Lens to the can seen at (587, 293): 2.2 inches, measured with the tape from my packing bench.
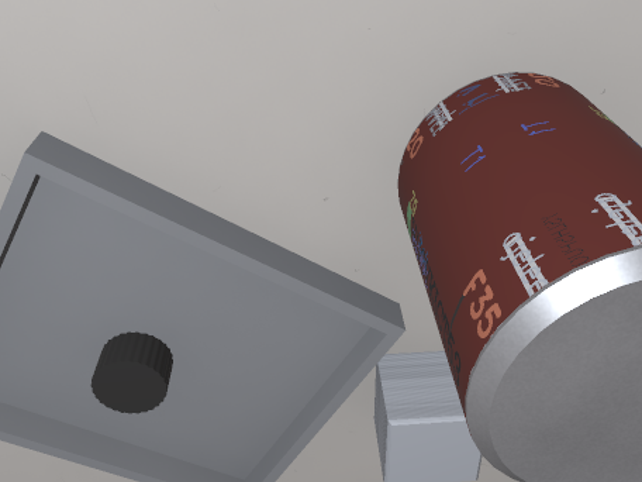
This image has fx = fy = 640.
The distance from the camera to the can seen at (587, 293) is 2.2 inches.
